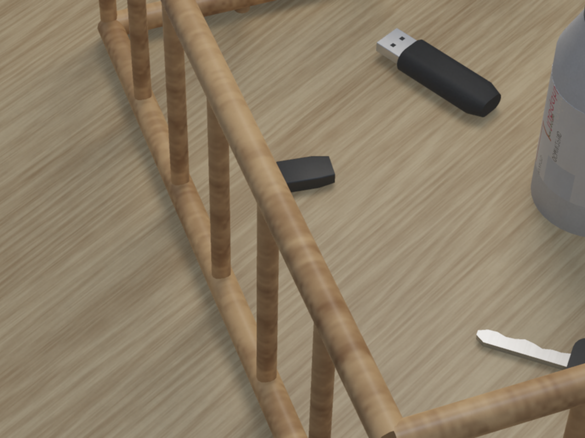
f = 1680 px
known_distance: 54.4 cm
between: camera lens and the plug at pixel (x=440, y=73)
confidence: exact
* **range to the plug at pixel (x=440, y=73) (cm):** 54.4
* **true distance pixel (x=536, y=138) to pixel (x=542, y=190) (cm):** 3.2
